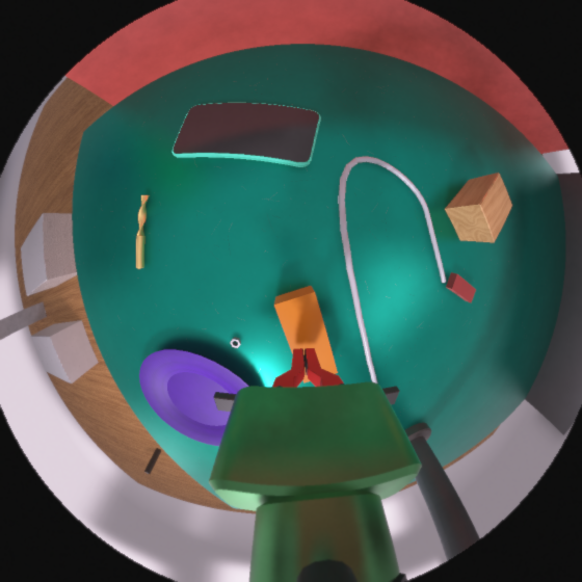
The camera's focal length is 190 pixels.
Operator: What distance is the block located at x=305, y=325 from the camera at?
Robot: around 16.4 centimeters
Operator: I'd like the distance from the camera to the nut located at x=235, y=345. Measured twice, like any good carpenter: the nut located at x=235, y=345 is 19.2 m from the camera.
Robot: That 19.2 m doesn't fit this picture. I'd estimate 19.2 centimeters.
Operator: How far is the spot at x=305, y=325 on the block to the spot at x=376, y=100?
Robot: around 27.2 centimeters
